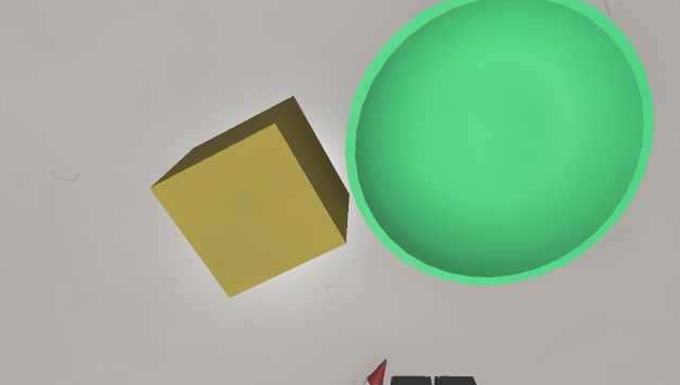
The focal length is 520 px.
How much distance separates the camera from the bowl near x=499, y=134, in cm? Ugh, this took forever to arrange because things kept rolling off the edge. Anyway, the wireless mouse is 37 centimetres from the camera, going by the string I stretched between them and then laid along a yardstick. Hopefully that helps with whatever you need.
16.9
